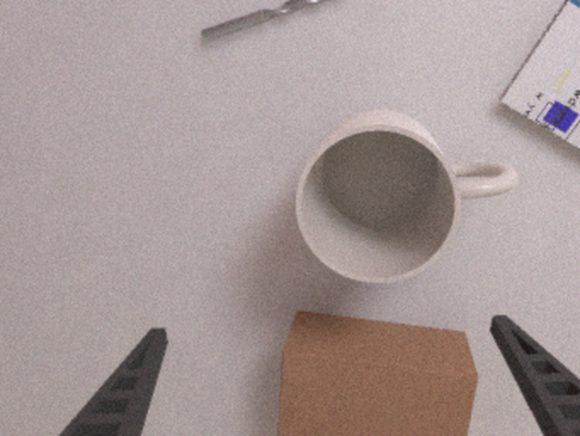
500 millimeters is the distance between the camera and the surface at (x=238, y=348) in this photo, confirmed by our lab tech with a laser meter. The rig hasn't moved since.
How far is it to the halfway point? It works out to 250 millimeters.
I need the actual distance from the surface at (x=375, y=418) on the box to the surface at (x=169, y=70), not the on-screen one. 335 millimeters
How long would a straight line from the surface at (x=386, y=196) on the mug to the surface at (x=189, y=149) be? It comes to 177 millimeters.
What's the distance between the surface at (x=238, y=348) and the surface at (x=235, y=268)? I get 84 millimeters.
